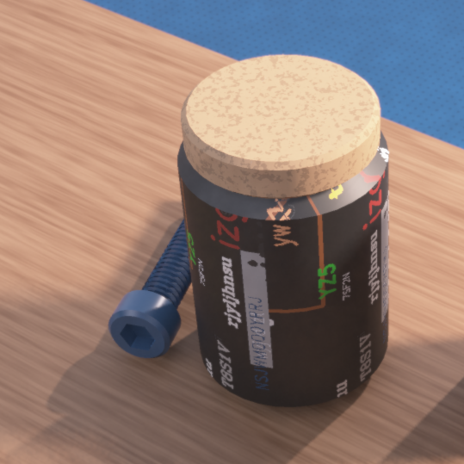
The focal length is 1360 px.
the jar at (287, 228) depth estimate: 44.3 centimetres
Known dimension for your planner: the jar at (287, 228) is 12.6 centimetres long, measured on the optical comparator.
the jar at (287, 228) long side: 12.6 centimetres
